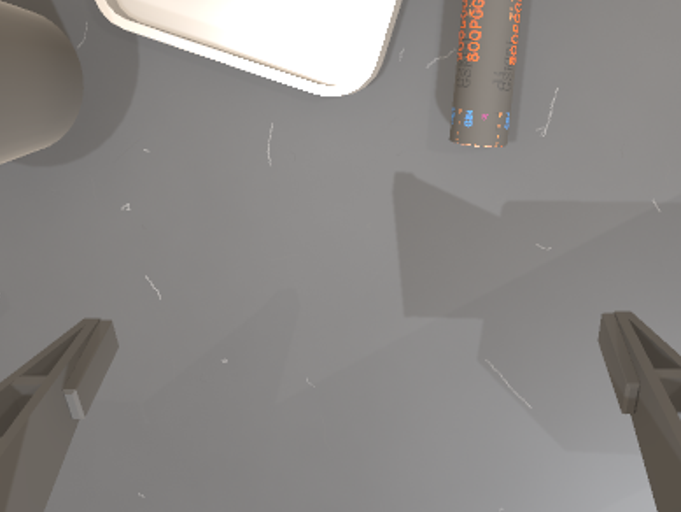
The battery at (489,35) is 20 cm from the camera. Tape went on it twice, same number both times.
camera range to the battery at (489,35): 20 cm
